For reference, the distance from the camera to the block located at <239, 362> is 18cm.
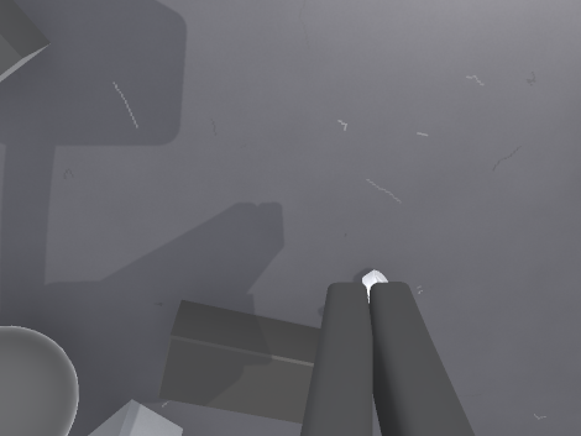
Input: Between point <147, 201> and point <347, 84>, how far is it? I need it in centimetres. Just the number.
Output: 7.4
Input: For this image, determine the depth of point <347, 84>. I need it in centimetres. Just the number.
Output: 14.8
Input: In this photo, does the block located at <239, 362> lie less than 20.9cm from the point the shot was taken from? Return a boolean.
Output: true
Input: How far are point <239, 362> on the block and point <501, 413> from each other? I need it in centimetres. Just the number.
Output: 11.7
